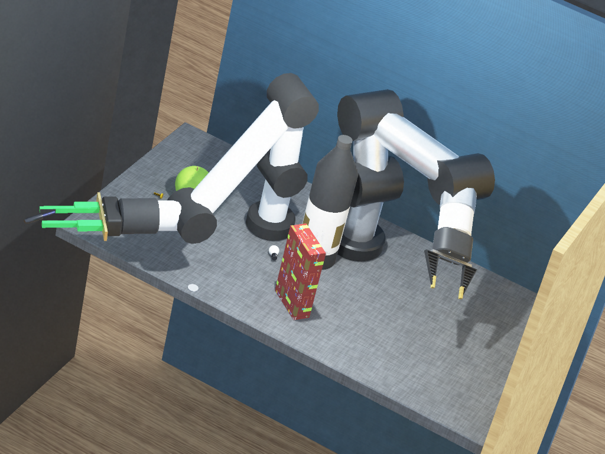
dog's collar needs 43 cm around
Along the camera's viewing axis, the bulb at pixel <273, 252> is 387 cm out.
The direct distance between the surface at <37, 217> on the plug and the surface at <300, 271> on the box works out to 53 cm.
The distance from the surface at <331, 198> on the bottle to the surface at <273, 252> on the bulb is 20 cm.
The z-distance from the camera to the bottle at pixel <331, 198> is 377 cm.
